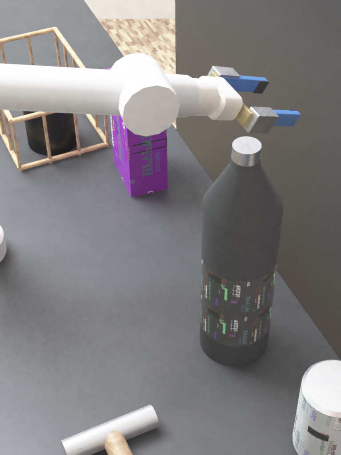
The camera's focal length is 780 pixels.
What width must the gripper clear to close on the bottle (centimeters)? 8.5 centimetres
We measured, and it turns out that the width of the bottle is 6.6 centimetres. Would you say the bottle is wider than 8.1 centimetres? no
